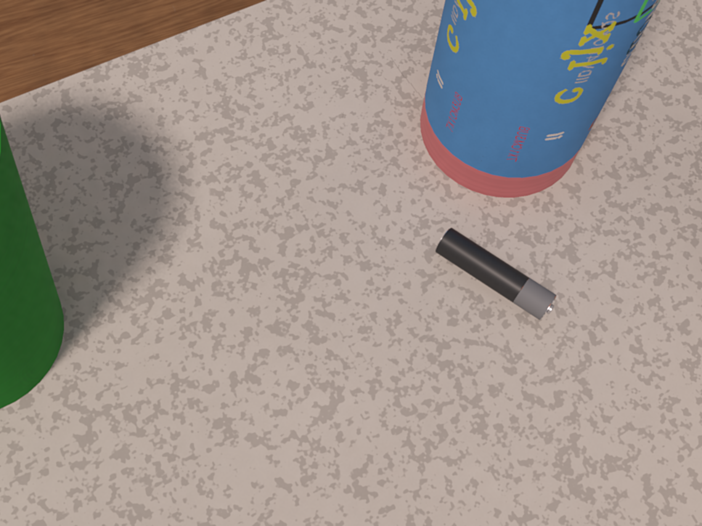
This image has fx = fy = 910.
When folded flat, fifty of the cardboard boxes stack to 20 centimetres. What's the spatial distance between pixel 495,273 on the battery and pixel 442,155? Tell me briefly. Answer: Around 5 centimetres.
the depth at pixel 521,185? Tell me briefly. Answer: Around 32.7 centimetres.
